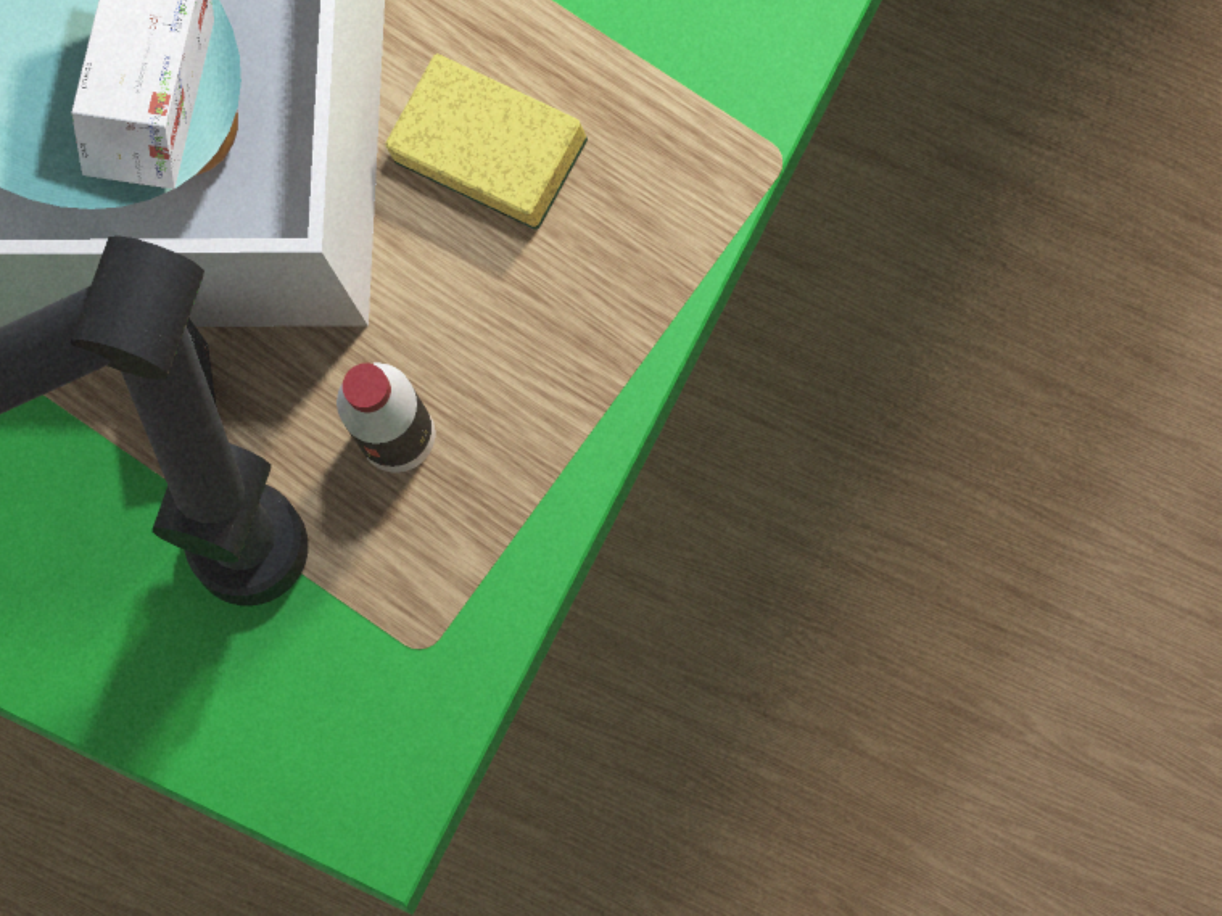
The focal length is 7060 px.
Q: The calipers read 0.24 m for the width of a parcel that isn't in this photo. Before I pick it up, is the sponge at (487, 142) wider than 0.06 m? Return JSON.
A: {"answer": true}
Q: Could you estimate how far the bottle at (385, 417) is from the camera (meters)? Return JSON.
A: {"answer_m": 4.6}
